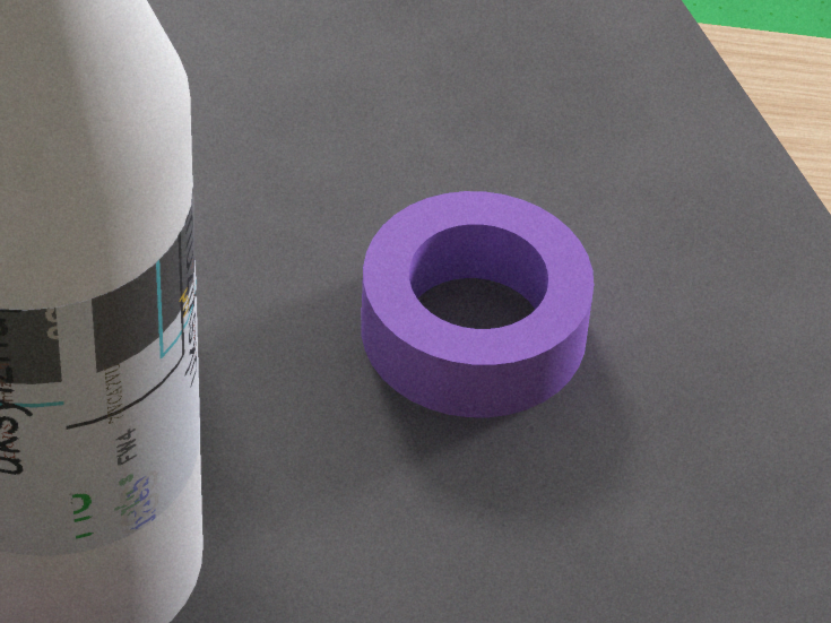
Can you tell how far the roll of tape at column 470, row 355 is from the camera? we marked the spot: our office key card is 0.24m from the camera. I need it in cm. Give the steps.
Actual span ≈ 5.2 cm
Opposite edges: (361, 299), (590, 308)
Apparent span = √((590 - 361)² + (308 - 299)²) = 229 px
Focal length ≈ 2850 px
Distance = focal length × actual span / apparent span = 2850 × 5.2 / 229 = 64.7 cm
